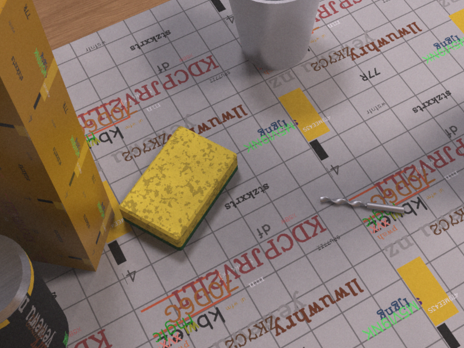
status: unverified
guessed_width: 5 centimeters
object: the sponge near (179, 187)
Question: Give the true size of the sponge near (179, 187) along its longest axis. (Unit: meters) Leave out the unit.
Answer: 0.09

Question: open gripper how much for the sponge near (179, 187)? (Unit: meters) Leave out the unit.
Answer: 0.061

